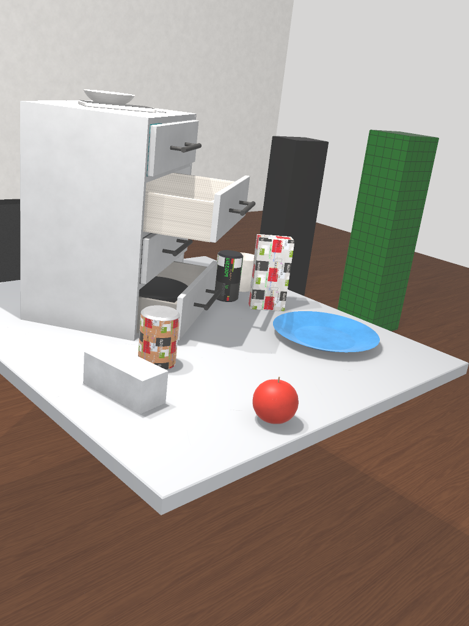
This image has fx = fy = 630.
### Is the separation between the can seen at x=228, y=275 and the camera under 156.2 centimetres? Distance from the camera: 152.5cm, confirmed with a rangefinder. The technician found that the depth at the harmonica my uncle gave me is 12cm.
yep

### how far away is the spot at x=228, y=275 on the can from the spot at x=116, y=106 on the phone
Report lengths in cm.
roughly 47.4 centimetres

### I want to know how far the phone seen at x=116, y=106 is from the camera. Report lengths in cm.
roughly 124.2 centimetres

